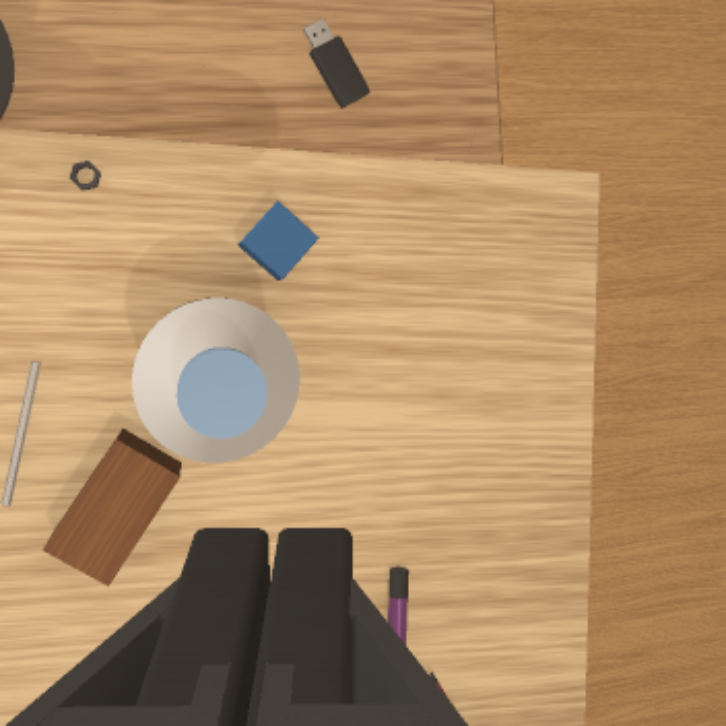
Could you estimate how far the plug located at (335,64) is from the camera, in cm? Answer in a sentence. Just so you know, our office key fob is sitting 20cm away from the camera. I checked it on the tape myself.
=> The distance from the camera to the plug located at (335,64) is 40.4cm.
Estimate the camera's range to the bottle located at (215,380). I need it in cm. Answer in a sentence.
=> The z-distance from the camera to the bottle located at (215,380) is 26.6cm.
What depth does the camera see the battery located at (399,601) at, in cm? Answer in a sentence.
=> Measured from the camera, the battery located at (399,601) is 43.2cm away.
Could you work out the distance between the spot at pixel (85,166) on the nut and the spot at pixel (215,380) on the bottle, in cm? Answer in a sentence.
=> Between the spot at pixel (85,166) on the nut and the spot at pixel (215,380) on the bottle, the distance is 17.8cm.
